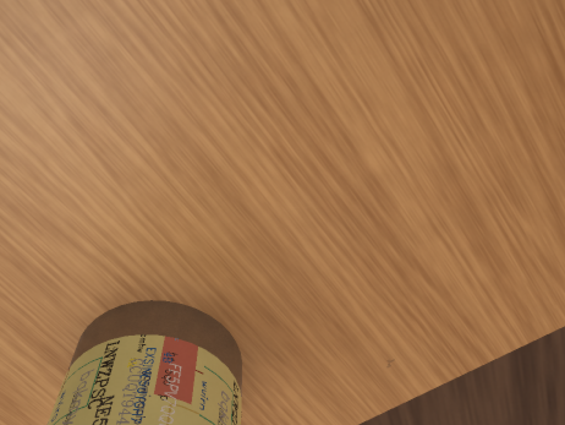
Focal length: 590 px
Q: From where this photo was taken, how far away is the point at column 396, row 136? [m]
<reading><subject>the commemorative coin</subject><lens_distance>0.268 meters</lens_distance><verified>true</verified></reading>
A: 0.156
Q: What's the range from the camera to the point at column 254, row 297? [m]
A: 0.182
